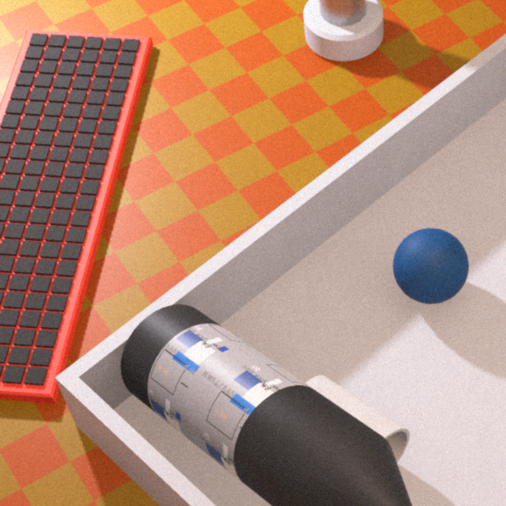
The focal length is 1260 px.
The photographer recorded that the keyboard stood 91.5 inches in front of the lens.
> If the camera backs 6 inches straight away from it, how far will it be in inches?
97.5 inches.
